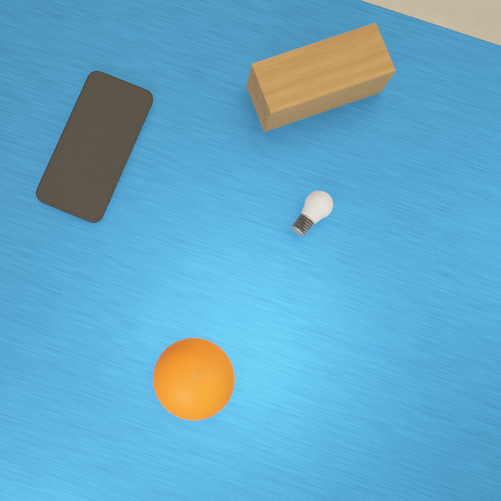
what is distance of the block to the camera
0.804 m
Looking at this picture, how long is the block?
0.136 m
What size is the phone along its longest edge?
0.144 m
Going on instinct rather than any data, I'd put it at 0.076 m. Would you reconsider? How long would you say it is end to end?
0.144 m
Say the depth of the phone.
0.84 m
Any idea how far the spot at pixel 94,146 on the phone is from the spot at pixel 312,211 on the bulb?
0.223 m
